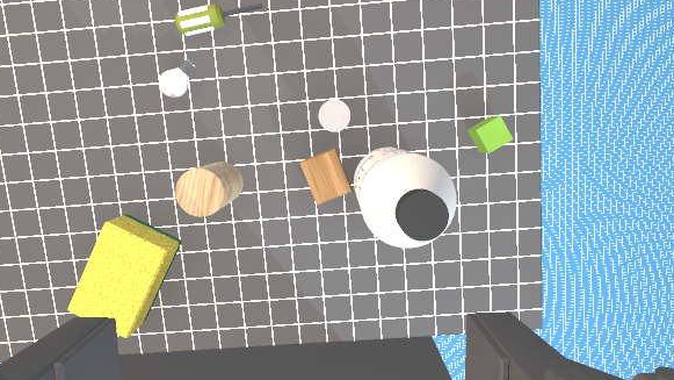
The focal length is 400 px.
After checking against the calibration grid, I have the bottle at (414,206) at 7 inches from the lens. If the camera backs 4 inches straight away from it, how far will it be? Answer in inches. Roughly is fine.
11
